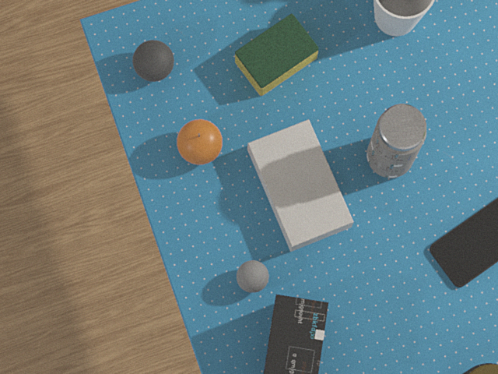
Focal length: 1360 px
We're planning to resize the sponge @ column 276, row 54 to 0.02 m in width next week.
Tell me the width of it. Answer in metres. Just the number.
0.07

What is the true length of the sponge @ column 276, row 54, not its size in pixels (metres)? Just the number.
0.1

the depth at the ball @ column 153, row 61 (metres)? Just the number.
1.83

